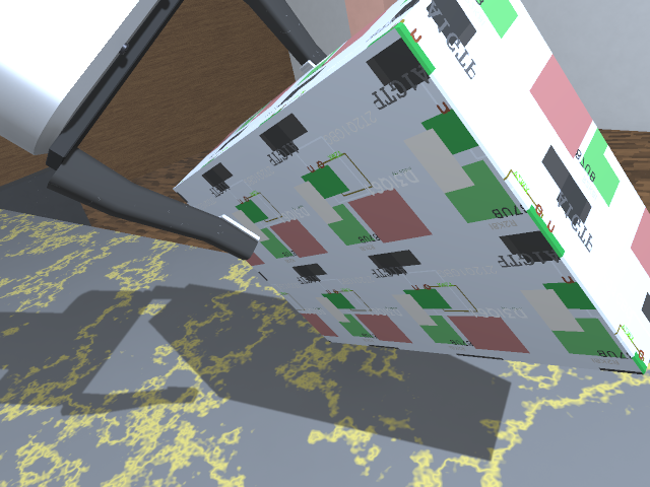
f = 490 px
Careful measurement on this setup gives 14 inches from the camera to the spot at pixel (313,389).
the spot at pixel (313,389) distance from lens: 14 inches
